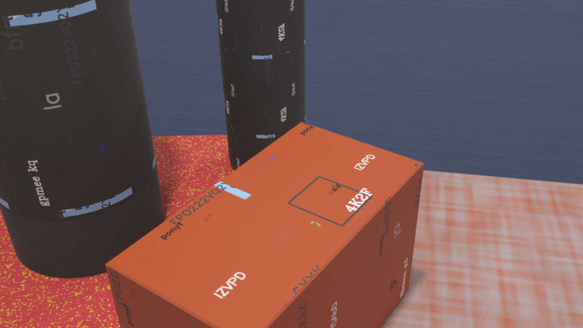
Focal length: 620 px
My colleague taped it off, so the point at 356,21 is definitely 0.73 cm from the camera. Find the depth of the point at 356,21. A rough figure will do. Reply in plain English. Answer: That 0.73 cm doesn't fit this picture. I'd estimate 0.73 m.
